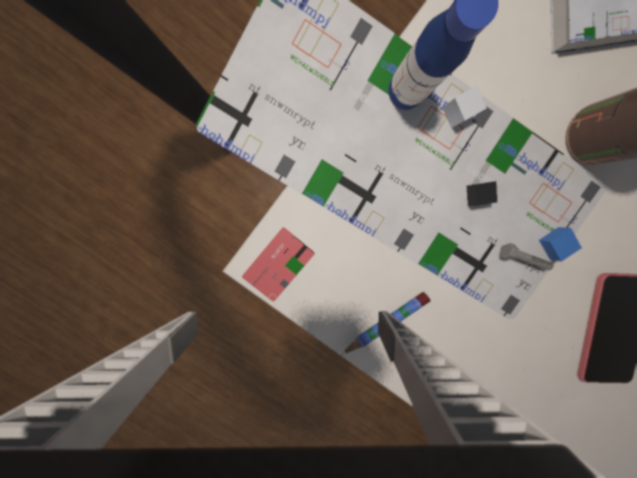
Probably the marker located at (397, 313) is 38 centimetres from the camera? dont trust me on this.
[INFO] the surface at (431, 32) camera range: 19 centimetres
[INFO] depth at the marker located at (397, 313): 32 centimetres
